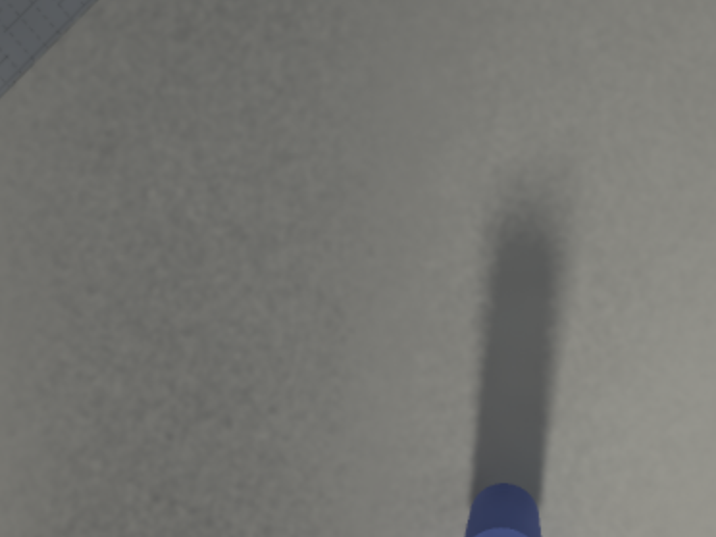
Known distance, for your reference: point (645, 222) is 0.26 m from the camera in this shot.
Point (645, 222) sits 0.26 m from the camera.
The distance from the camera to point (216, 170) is 0.29 m.
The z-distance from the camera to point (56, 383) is 0.3 m.
